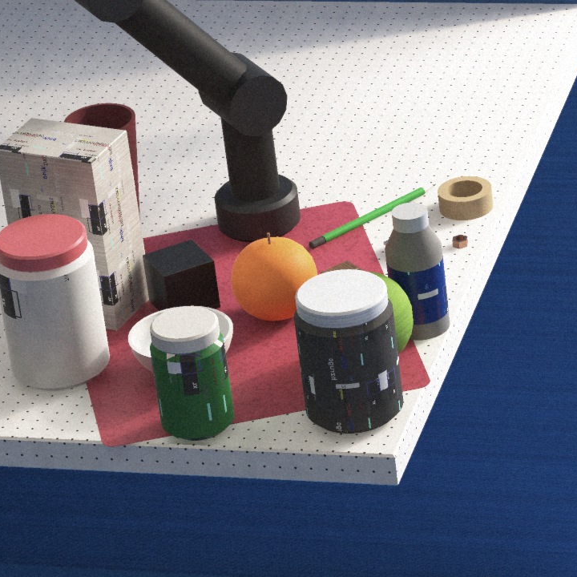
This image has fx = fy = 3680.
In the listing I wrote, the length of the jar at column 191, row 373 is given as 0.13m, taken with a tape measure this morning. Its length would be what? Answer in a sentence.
The true length of the jar at column 191, row 373, not its pixel size, is 0.13m.
